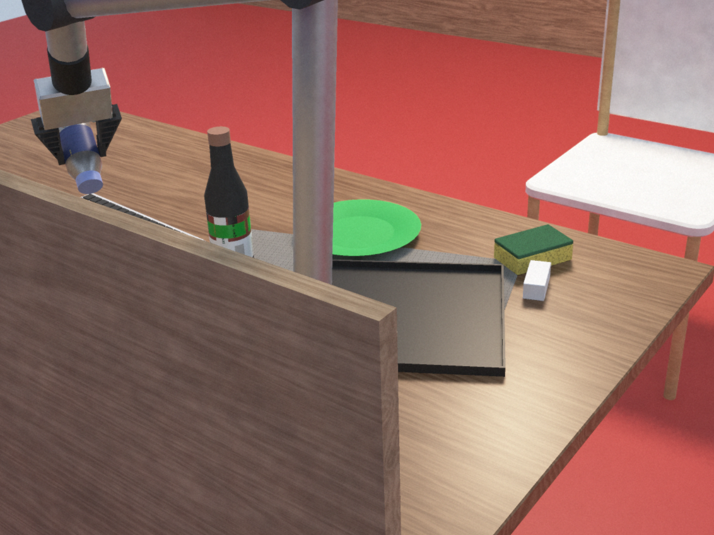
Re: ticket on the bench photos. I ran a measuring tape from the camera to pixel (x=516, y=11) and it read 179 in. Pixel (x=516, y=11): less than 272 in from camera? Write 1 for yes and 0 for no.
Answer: 1
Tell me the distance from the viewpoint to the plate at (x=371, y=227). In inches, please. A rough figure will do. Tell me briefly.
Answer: The camera is 56 in from the plate at (x=371, y=227).
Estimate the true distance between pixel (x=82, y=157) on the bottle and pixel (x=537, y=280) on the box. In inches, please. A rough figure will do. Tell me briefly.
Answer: 23 in
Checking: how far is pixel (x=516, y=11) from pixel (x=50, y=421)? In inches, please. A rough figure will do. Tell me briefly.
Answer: Straight line: 159 in.
